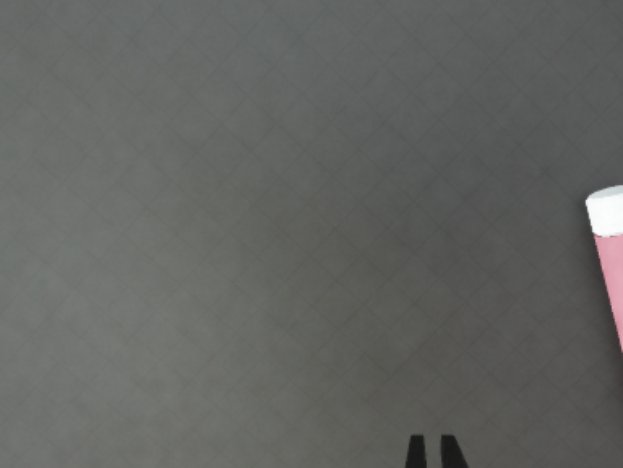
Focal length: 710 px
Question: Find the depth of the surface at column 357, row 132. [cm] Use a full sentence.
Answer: Relative to the camera, the surface at column 357, row 132 sits at a depth of 19.5 cm.

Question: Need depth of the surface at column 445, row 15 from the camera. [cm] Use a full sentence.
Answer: The surface at column 445, row 15 sits 18.8 cm from the camera.

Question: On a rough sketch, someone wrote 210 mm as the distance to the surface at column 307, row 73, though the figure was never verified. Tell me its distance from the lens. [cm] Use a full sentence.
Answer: The z-distance from the camera to the surface at column 307, row 73 is 19.3 cm.

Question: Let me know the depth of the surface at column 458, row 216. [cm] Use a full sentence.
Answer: Measured from the camera, the surface at column 458, row 216 is 19.6 cm away.

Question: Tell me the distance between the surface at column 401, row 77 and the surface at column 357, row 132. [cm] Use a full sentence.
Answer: Between the surface at column 401, row 77 and the surface at column 357, row 132, the distance is 1.9 cm.

